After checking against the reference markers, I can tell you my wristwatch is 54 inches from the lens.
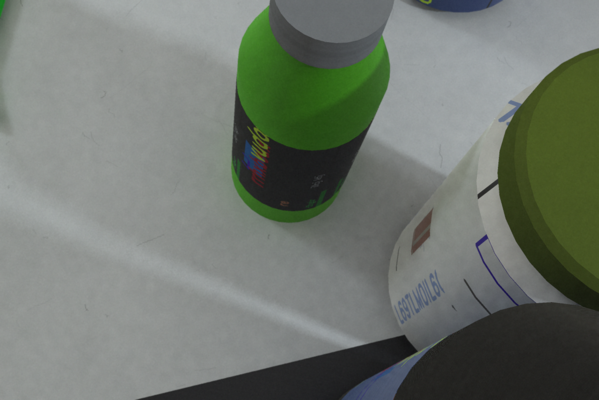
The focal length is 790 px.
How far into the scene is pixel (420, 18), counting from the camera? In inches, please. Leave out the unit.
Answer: 13.2
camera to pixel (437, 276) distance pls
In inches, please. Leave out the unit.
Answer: 9.1
